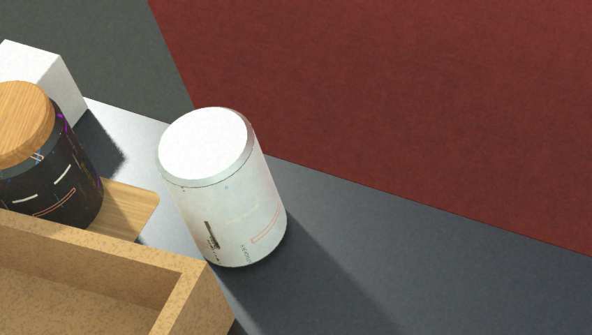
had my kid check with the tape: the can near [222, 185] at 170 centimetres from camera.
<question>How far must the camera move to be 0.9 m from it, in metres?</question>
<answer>0.8 m</answer>
